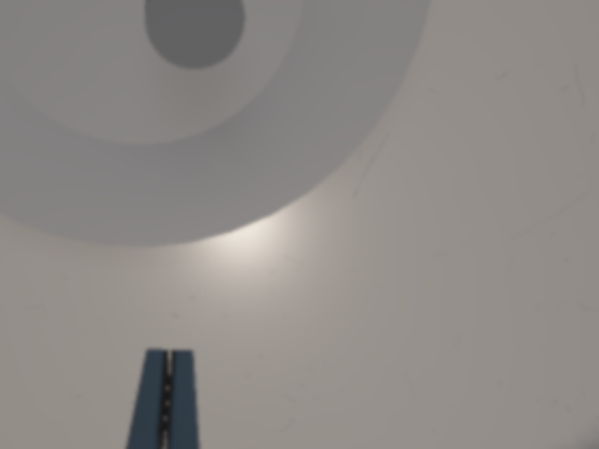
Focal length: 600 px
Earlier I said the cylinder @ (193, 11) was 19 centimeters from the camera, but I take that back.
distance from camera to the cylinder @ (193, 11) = 22 centimeters.
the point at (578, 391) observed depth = 47 centimeters.
